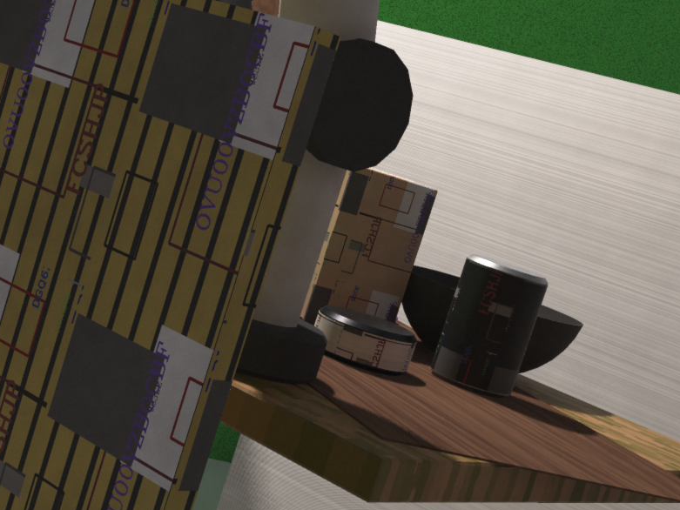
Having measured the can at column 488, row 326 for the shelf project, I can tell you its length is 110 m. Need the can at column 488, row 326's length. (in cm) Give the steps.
110 m can't be right, so I'll go by the picture.
Distance from the camera ~ 119.4 cm
Edges: (468, 389), (509, 265)
Apparent span = sqrt((509 - 468)**2 + (389 - 265)**2) = 131 px
Focal length ~ 1410 px
True span = distance from the camera * apparent span / focal length = 119.4 * 131 / 1410 = 11.1 cm
